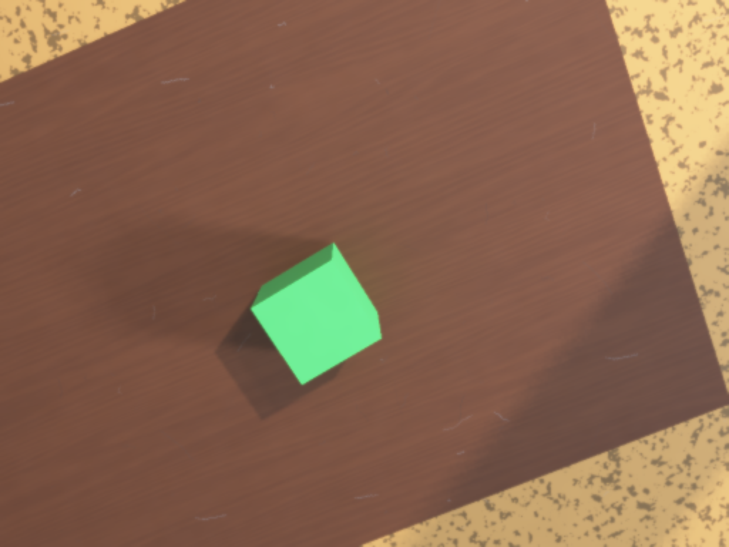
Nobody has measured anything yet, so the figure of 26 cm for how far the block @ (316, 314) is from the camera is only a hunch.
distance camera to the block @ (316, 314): 34.9 cm
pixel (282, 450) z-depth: 41.7 cm
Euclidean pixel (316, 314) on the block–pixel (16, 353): 18.3 cm
